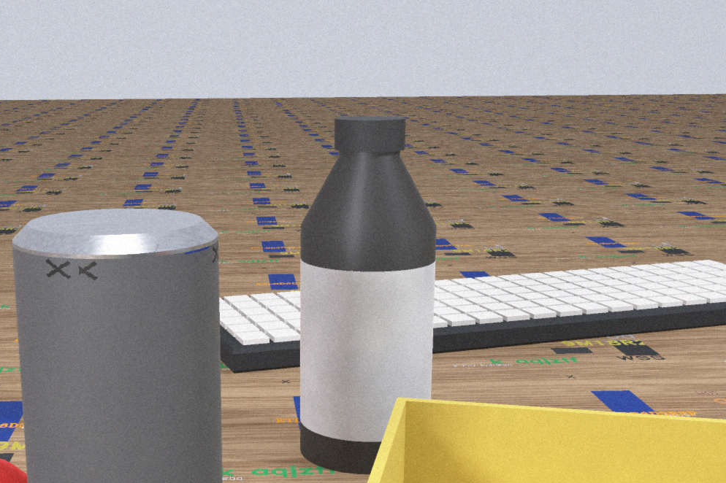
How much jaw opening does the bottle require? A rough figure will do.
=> 6 cm
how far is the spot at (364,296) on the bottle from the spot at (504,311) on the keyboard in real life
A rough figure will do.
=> 26 cm
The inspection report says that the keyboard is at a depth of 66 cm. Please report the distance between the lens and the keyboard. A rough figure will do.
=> 66 cm
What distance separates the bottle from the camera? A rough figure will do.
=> 43 cm
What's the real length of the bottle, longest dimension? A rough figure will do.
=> 15 cm
